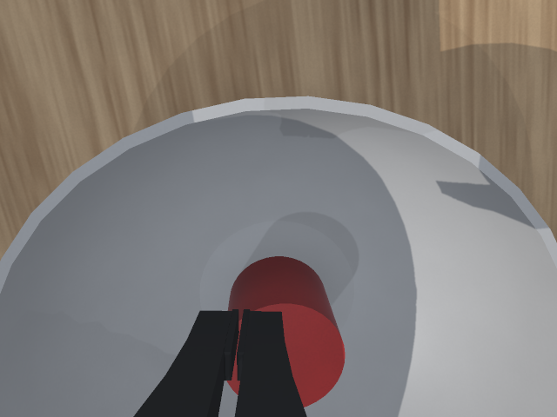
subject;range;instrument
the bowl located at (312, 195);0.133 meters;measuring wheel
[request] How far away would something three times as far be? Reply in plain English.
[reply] Going by the figure you gave, it's 0.399 meters.
